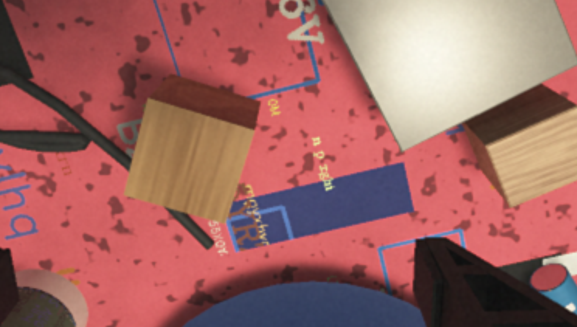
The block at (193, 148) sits 221 mm from the camera.
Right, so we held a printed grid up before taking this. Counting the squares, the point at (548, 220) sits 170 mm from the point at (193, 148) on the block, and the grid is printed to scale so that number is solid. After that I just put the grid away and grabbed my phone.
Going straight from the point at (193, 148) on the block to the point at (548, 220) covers 170 mm.
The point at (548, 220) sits 276 mm from the camera.
